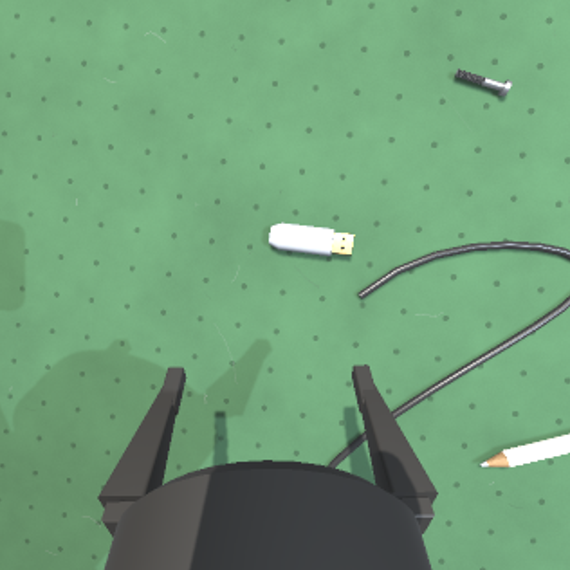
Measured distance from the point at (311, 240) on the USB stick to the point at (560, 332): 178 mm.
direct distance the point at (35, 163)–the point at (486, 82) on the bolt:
322 mm
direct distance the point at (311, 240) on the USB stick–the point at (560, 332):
178 mm
